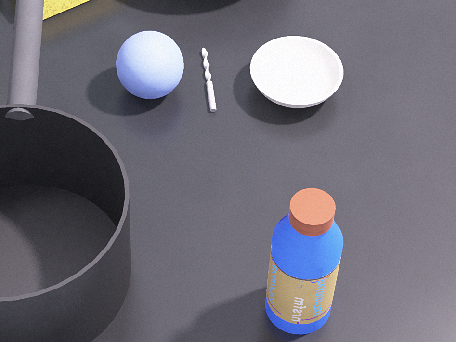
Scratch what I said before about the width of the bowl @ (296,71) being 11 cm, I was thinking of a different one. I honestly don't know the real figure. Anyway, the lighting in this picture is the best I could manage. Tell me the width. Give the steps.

Distance ≈ 95.3 cm
Edges: (250, 72), (343, 72)
Span in pixels = 343 - 250 = 93 px
Focal length ≈ 1130 px
True span = distance * span in pixels / focal length = 95.3 * 93 / 1130 = 7.8 cm
